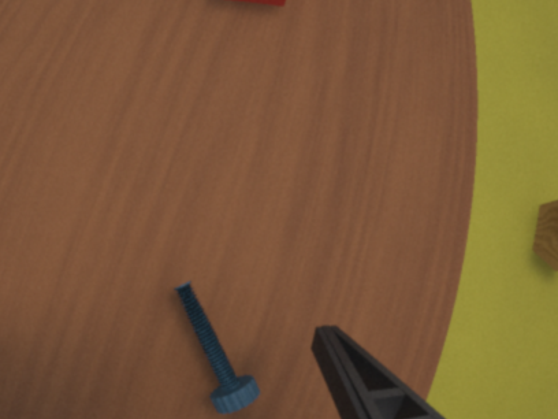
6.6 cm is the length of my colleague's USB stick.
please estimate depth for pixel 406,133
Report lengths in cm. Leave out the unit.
15

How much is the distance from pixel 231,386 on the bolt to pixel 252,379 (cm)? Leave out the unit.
0.6

